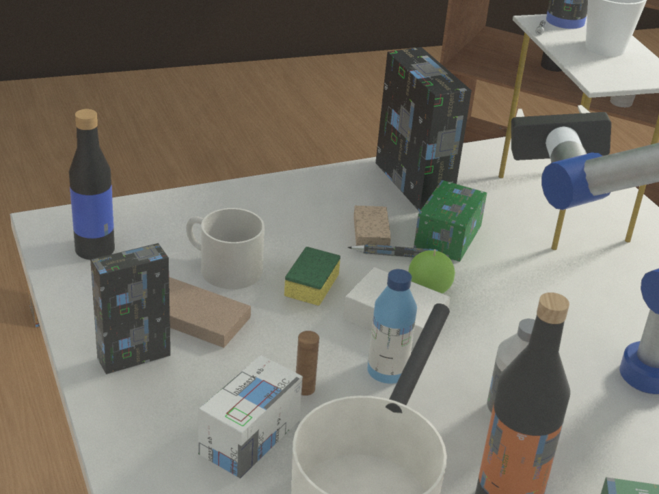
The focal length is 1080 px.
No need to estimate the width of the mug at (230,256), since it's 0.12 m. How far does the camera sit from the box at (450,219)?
The box at (450,219) has a depth from the camera of 1.98 m.

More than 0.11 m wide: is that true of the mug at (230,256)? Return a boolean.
True

